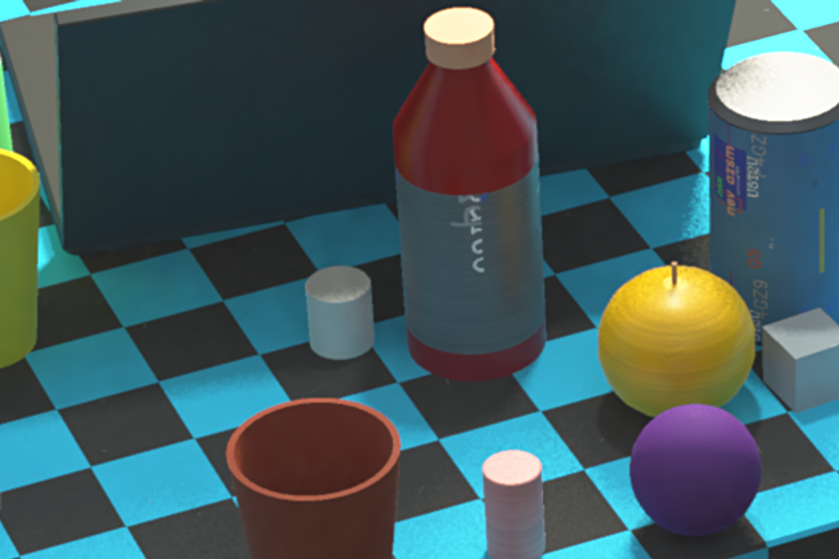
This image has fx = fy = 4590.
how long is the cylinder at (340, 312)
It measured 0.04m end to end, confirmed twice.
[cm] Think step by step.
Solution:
True span = 4.0 cm (given)
Answer: 4.0 cm
